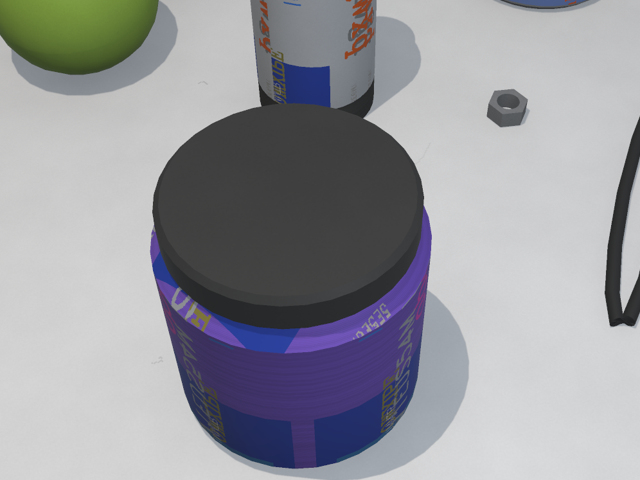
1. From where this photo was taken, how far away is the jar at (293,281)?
Estimated at 0.262 m.
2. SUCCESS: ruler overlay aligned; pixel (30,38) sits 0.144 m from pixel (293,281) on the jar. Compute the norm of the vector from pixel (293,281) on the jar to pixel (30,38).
I get 0.144 m.
